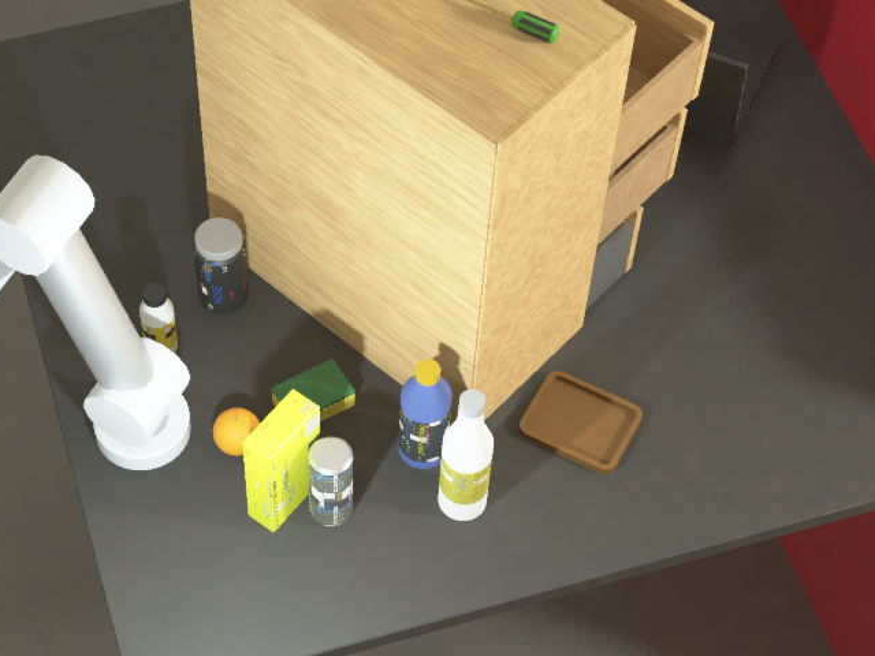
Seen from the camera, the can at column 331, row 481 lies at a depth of 232 cm.
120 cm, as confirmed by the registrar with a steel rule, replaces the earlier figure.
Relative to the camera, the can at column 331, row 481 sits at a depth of 120 cm.
